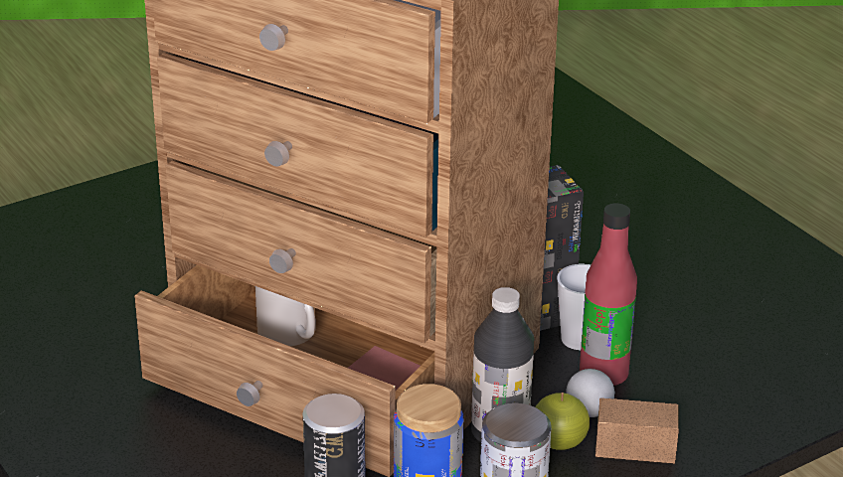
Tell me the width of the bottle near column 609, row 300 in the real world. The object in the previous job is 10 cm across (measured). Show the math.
Distance from the camera ≈ 207.5 cm
Endpoints: (584, 292), (635, 296)
Apparent span = √((635 - 584)² + (296 - 292)²) = 51 px
Focal length ≈ 1780 px
Real span = distance from the camera · apparent span / focal length = 207.5 · 51 / 1780 = 5.9 cm
